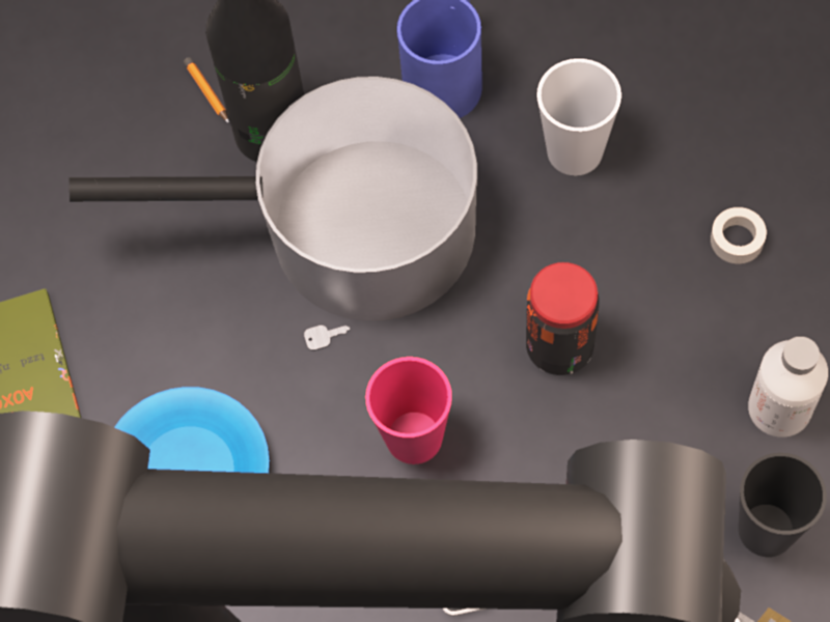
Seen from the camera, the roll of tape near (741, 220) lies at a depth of 5.6 ft.
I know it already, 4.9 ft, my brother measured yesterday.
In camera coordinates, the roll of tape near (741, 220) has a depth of 4.9 ft.
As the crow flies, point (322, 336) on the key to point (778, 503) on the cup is 1.3 ft.
